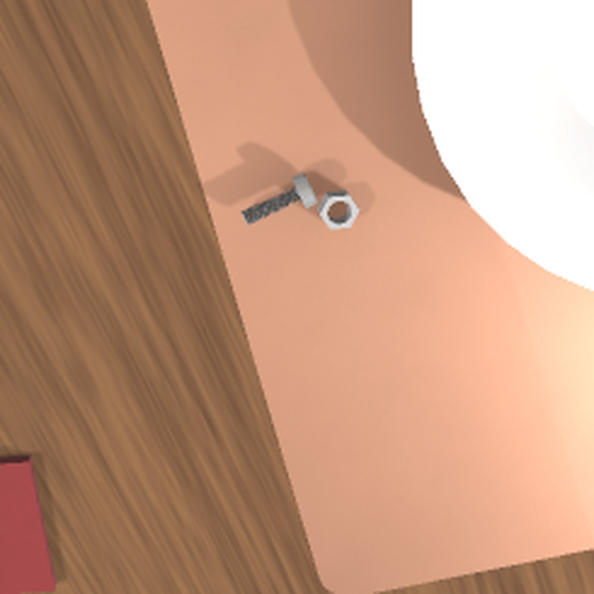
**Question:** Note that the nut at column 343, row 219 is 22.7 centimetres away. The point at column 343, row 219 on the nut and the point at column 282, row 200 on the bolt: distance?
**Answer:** It comes to 2 centimetres.

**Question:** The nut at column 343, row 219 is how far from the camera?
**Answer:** 22.7 centimetres from the camera.

